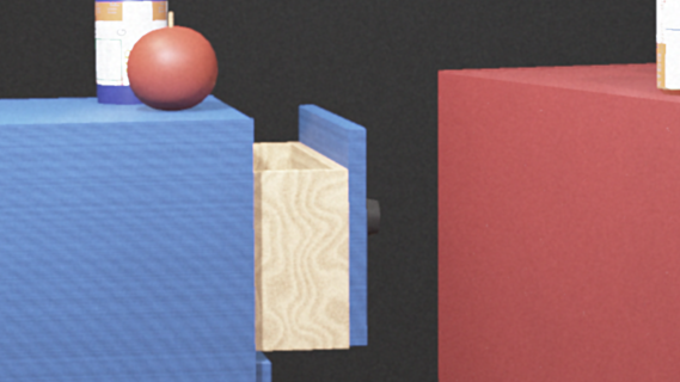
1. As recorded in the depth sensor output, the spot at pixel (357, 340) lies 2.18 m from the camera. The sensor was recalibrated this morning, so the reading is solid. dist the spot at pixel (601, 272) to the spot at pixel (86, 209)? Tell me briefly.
Straight line: 0.45 m.
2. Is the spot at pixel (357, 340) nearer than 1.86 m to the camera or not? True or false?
False.
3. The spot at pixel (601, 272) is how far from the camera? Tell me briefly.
The camera is 1.96 m from the spot at pixel (601, 272).
